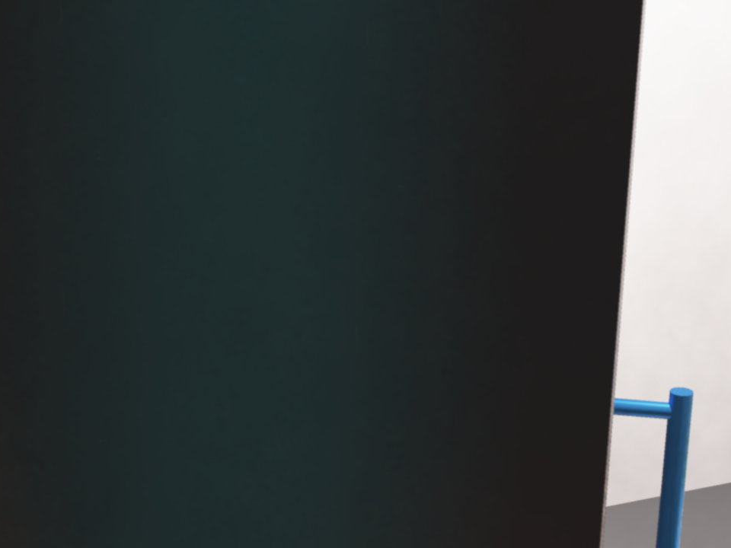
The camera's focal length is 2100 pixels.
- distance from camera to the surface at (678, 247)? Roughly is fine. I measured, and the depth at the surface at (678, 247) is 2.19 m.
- The camera is 2.19 m from the surface at (678, 247).
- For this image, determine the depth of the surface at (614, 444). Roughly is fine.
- The depth is 2.23 m.
